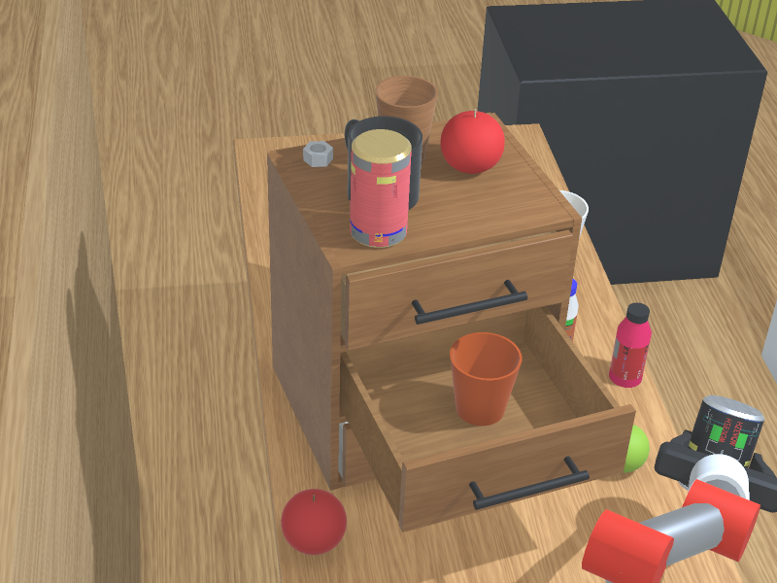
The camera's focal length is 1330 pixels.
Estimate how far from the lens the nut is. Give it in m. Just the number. 1.63
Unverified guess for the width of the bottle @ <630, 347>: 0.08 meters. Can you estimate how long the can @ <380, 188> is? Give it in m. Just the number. 0.13
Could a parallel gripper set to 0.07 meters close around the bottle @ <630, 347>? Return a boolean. true
